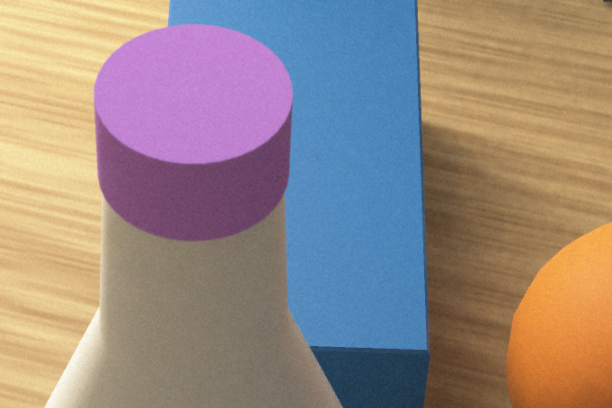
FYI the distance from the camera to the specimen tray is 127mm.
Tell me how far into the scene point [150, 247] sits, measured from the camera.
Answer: 337mm
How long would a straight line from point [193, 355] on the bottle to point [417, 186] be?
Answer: 211mm
